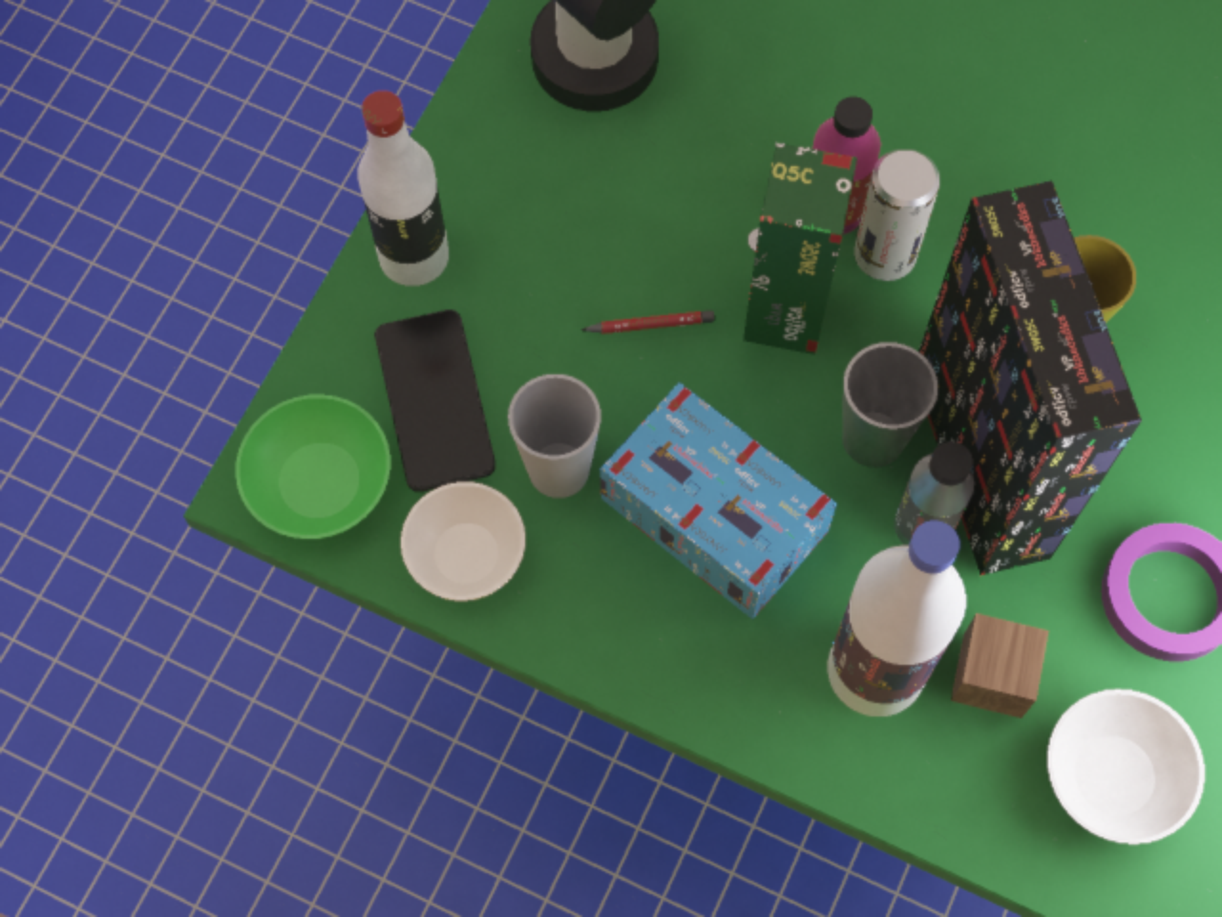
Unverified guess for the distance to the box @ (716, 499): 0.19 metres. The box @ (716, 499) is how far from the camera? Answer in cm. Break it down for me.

Physical size ≈ 11.0 cm
Edges: (672, 552), (759, 443)
Size in pixels = √((759 - 672)² + (552 - 443)²) = 139 px
Focal length ≈ 1890 px
Distance = focal length × physical size / size in pixels = 1890 × 11.0 / 139 = 149.6 cm
